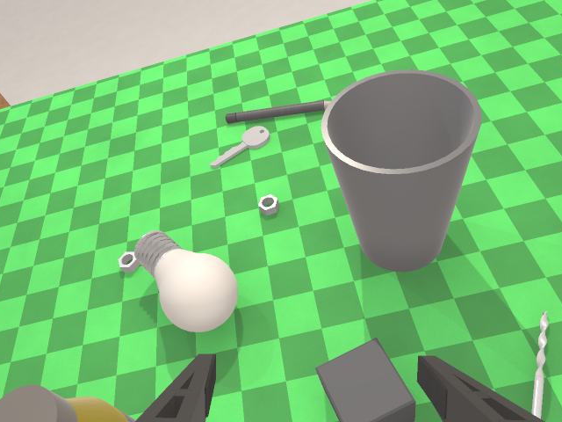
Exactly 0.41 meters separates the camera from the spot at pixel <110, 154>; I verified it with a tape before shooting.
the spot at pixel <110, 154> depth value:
0.41 meters
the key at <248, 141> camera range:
0.376 meters
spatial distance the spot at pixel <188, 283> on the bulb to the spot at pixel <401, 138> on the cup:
0.145 meters
